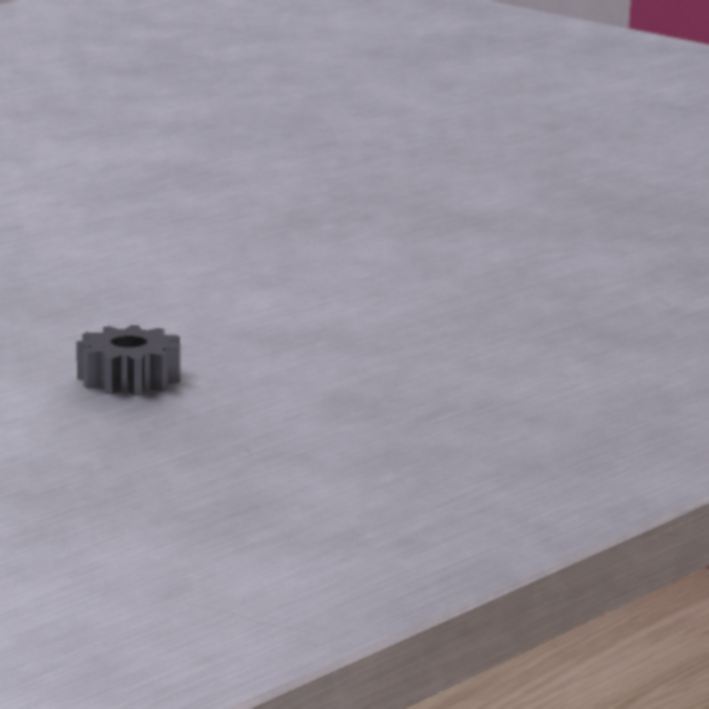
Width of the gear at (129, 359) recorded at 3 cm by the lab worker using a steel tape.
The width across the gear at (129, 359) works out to 3 cm.
